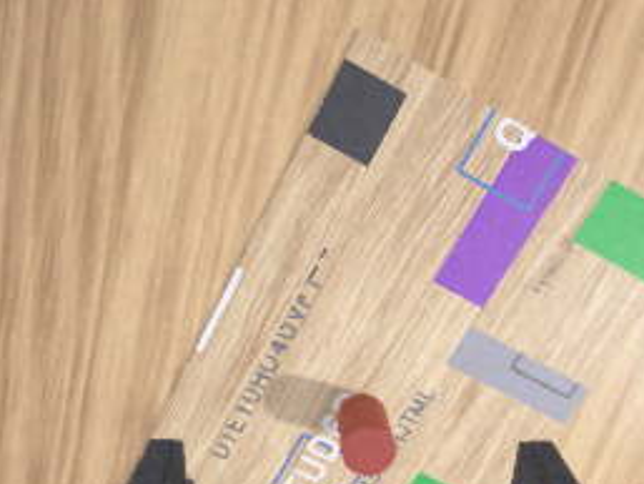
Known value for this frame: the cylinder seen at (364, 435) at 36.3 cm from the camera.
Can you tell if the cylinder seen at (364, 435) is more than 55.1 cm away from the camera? no
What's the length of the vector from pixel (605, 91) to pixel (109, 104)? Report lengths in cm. 24.2
